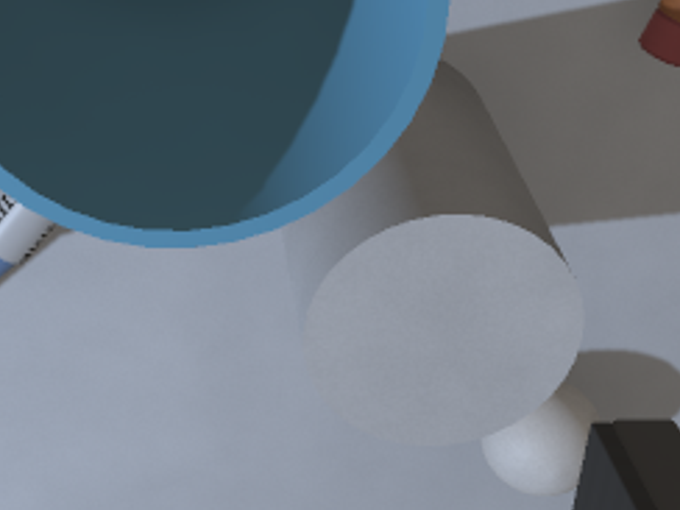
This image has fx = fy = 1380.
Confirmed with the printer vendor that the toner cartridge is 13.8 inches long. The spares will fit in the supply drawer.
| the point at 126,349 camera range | 13.8 inches |
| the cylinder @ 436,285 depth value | 10.2 inches |
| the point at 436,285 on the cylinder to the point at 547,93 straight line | 3.4 inches |
